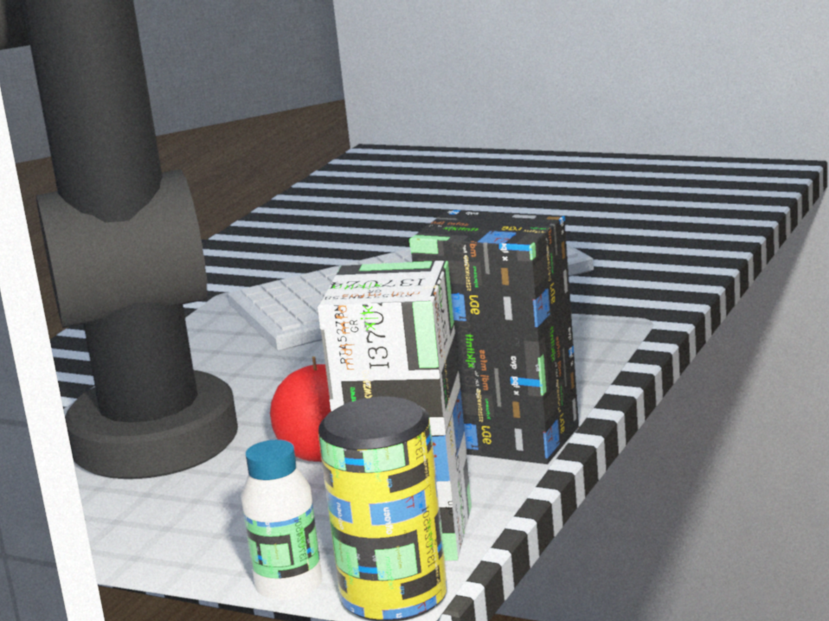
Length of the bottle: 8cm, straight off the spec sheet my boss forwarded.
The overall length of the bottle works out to 8cm.
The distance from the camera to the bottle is 83.2cm.
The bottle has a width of 3.4cm.
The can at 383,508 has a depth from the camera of 79cm.
